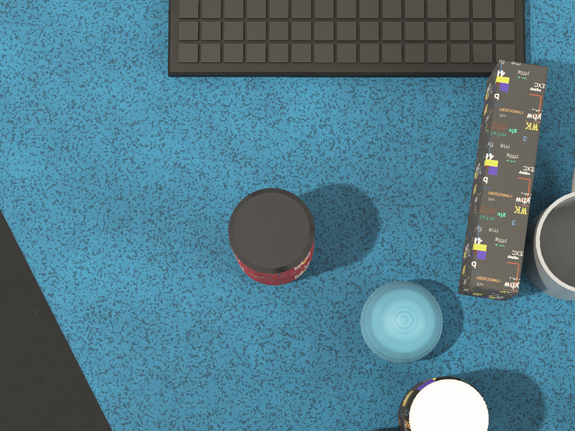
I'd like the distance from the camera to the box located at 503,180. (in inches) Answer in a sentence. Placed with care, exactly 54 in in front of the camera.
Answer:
The depth is 54 in.
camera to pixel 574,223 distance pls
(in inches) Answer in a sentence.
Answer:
The depth is 57.5 in.
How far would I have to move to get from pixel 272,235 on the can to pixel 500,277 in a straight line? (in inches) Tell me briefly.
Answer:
Straight line: 8.2 in.
